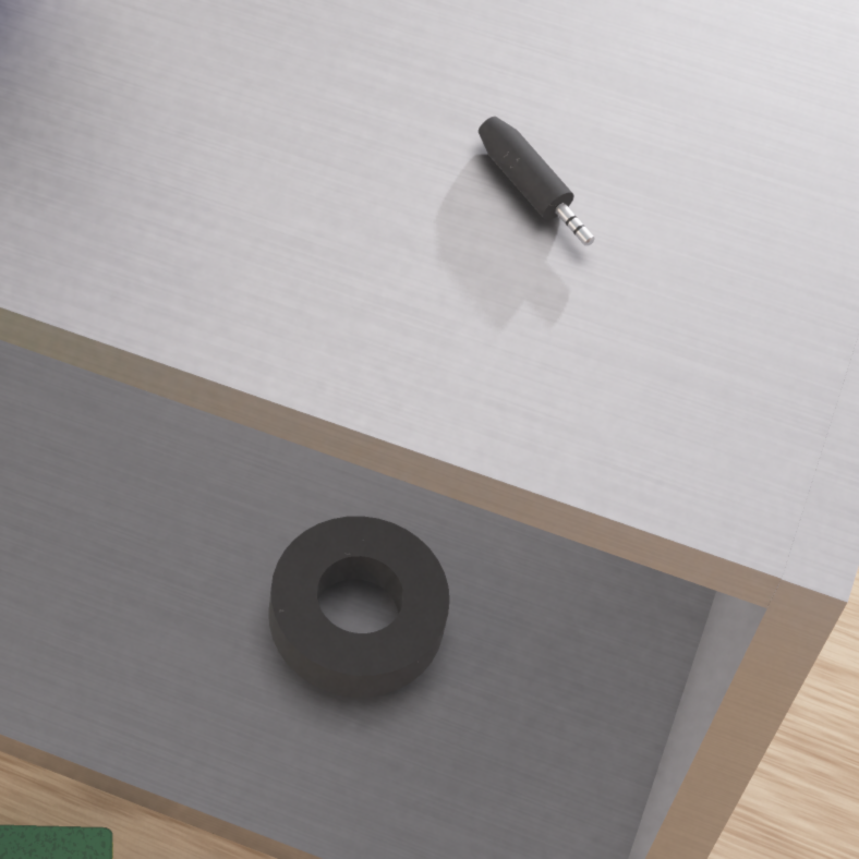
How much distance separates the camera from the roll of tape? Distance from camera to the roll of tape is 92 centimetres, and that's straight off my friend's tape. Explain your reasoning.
Depth = 92.0 cm (as stated)
So the depth is 92.0 cm.
